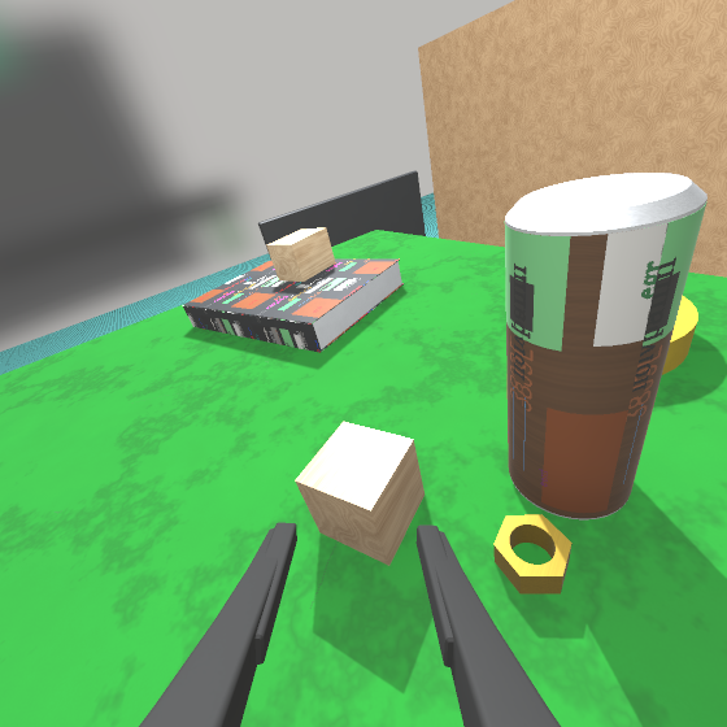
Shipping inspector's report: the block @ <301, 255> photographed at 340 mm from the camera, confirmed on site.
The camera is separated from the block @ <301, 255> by 340 mm.
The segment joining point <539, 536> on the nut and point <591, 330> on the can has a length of 75 mm.
